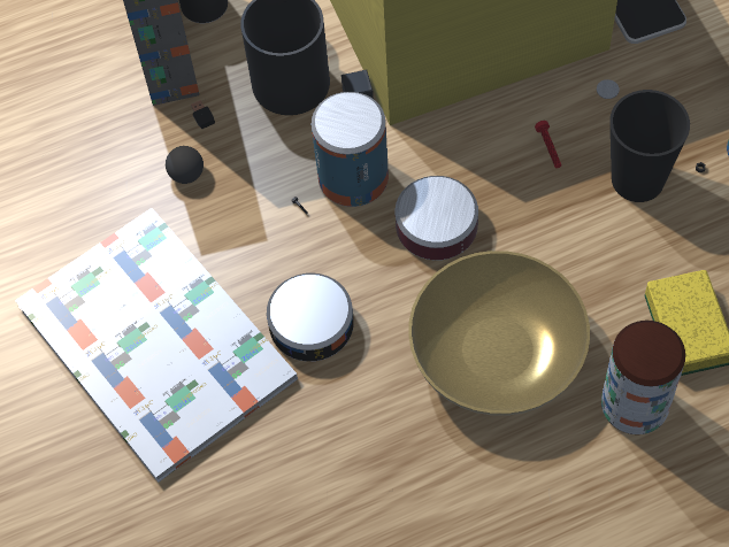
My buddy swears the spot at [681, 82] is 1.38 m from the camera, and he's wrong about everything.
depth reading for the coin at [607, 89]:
1.7 m
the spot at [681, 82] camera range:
1.7 m
